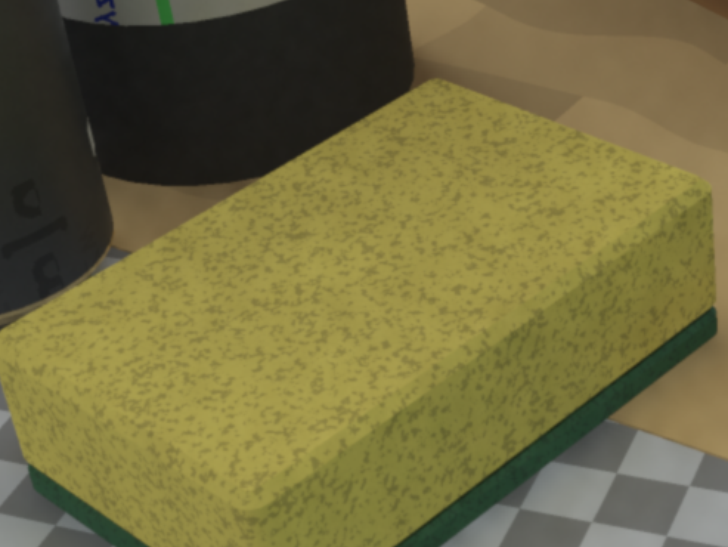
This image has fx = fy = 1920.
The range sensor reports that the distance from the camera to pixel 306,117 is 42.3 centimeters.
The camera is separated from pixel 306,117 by 42.3 centimeters.
